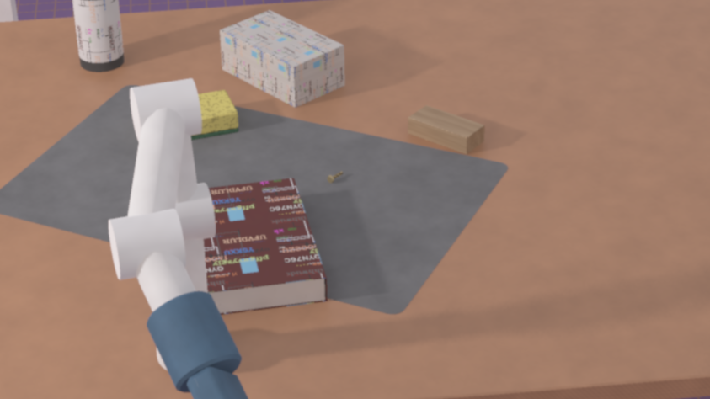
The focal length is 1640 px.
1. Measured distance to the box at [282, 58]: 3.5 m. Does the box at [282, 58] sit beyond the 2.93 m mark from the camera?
Yes
